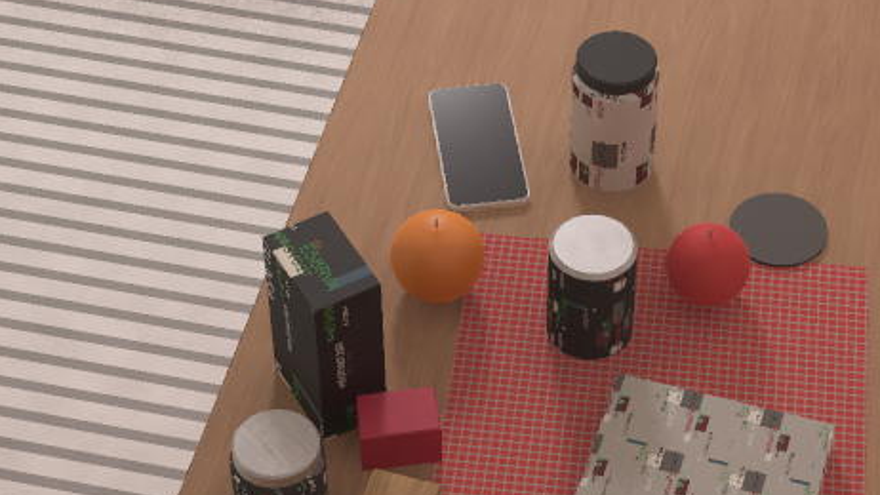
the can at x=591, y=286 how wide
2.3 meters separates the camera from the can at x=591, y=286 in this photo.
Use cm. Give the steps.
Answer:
Depth = 230.0 cm (as stated)
Edge pixels: (547, 285), (633, 289)
Size in the image = sqrt((633 - 547)^2 + (289 - 285)^2) = 86 px
Focal length ≈ 2360 px
Actual size = depth * size in the image / focal length = 230.0 * 86 / 2360 = 8.4 cm
